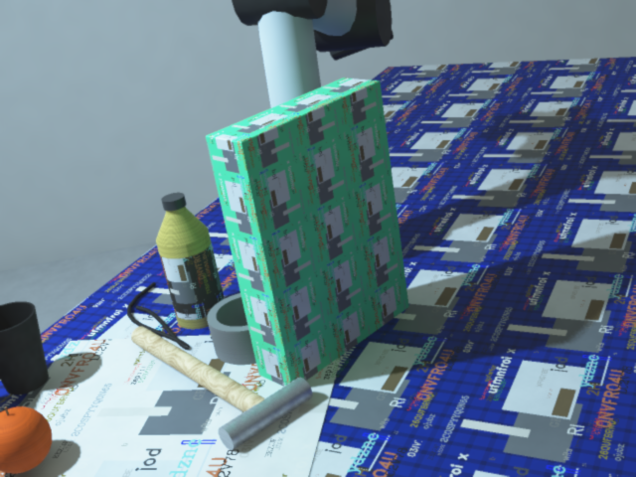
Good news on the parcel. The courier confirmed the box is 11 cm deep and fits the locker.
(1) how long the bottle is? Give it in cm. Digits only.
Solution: 18.5
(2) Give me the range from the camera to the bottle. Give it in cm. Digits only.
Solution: 108.1
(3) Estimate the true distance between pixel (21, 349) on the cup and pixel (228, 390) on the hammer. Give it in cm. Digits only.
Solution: 27.1
